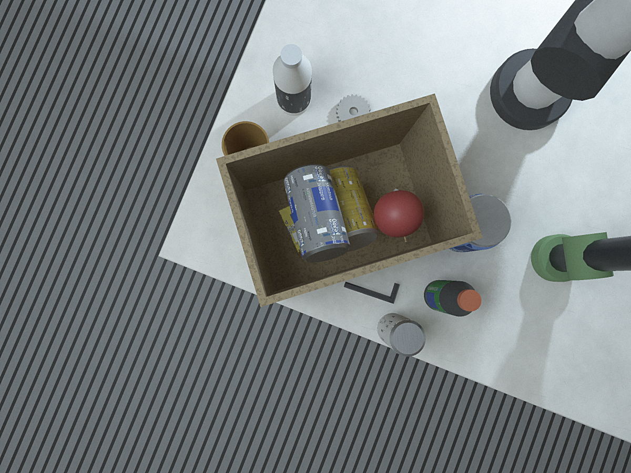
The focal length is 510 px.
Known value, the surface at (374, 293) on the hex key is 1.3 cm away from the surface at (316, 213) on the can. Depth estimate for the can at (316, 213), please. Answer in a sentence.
It's about 66.9 cm away.
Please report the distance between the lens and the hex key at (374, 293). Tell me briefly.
Close to 86.9 cm.
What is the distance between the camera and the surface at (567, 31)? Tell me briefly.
Around 67.9 cm.
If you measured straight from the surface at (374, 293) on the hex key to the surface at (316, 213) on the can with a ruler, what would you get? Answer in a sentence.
Roughly 25.6 cm. The 1.3 cm figure must have the wrong number or unit.
